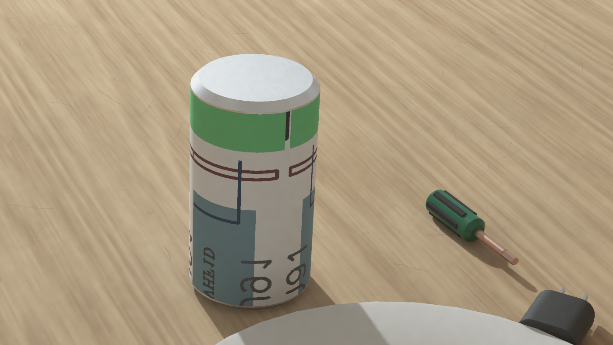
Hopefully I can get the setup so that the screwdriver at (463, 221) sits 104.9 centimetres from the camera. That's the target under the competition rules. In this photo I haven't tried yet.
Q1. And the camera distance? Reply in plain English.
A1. 84 centimetres or so.

